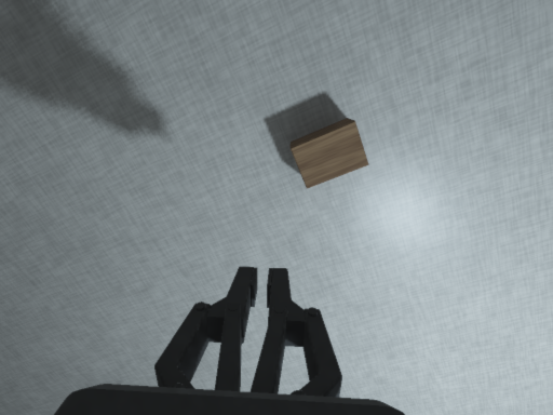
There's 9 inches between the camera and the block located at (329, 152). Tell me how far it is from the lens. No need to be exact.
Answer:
That's 9 inches.
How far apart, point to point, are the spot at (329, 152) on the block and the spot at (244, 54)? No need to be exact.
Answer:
I get 4 inches.
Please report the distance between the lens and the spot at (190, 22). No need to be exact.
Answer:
9 inches.
